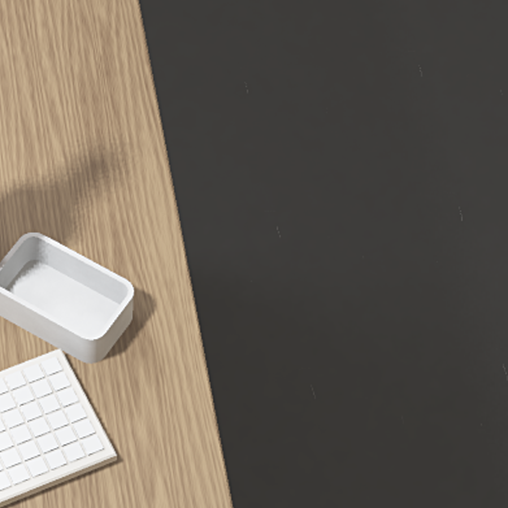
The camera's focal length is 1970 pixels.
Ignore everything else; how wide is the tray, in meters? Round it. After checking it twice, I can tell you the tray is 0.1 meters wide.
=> 0.1 meters
